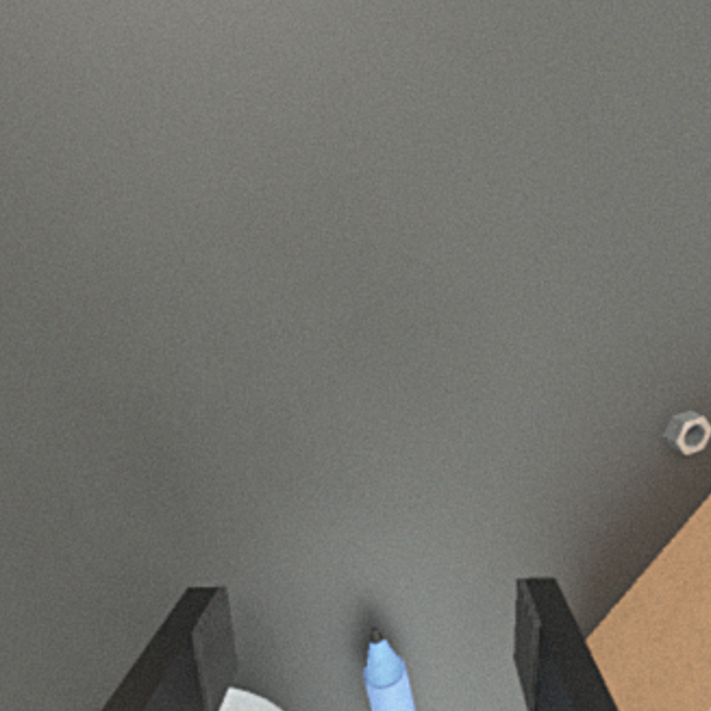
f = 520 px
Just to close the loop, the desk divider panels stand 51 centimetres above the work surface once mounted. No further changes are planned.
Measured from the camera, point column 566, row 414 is 16.2 centimetres away.
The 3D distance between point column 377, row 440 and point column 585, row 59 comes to 11.6 centimetres.
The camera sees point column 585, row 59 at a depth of 14 centimetres.
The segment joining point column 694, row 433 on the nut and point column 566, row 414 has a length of 5.3 centimetres.
